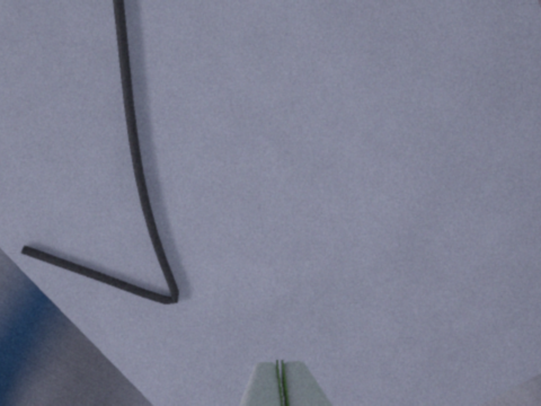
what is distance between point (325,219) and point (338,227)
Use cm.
about 1.1 cm
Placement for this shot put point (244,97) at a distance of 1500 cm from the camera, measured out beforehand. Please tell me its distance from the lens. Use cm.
I think there's been a mix-up: it looks like 30.9 cm, not 1500 cm.
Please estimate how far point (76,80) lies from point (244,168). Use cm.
about 11.1 cm
